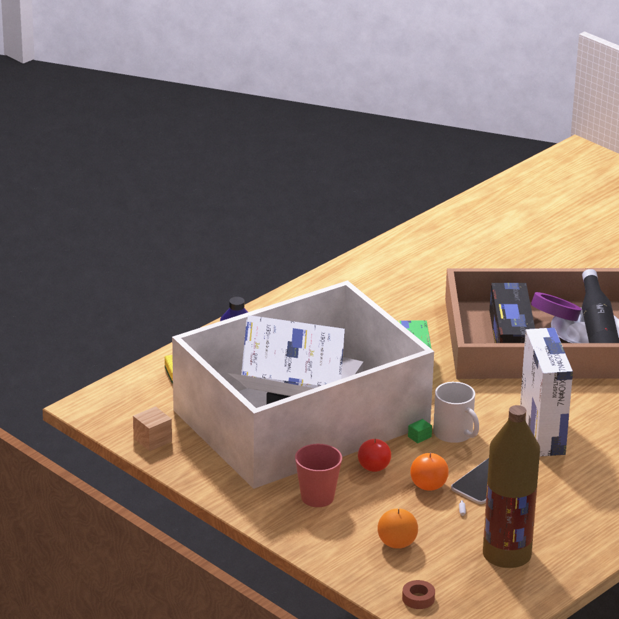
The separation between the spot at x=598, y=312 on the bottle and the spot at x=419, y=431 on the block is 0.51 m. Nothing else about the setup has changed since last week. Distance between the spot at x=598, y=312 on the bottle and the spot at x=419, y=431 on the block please Straight line: 0.51 m.
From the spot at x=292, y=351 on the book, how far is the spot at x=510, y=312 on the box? 0.54 m
